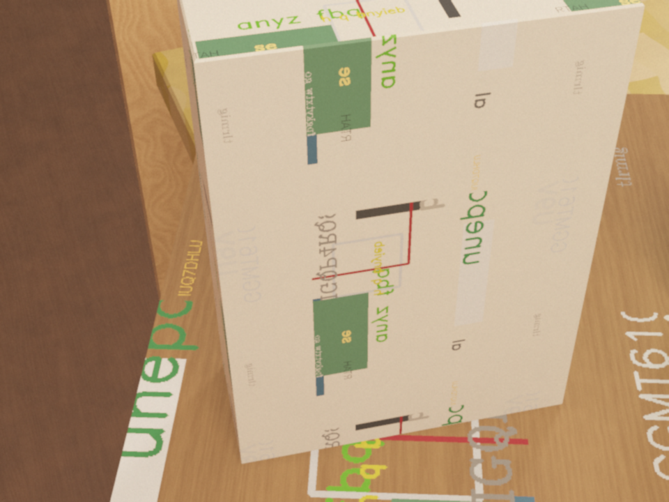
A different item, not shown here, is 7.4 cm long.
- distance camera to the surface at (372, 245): 39.2 cm
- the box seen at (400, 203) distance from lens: 38.1 cm
